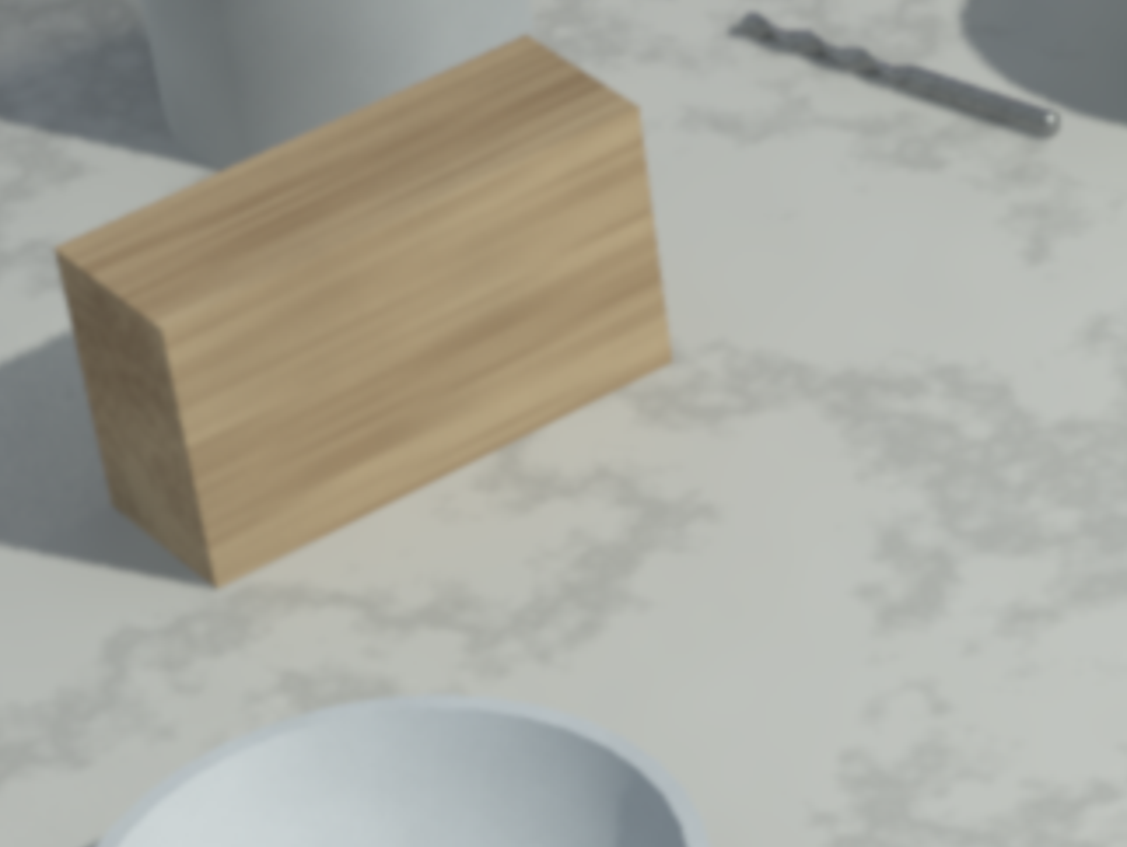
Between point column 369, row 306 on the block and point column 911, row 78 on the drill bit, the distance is 0.14 m.
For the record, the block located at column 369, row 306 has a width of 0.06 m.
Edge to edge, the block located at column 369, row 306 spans 0.06 m.
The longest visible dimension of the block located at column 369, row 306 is 0.1 m.
